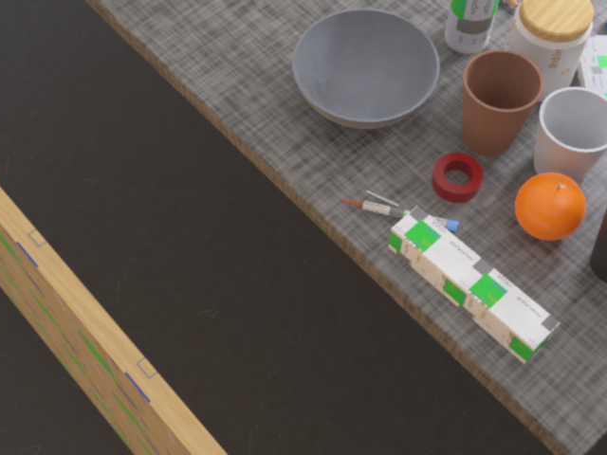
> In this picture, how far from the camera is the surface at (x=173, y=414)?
68.9 cm
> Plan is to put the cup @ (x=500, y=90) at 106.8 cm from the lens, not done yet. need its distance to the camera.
99.7 cm
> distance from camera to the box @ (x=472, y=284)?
87.9 cm
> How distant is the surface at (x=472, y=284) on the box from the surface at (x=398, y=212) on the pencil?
12.5 cm
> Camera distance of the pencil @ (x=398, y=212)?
95.7 cm
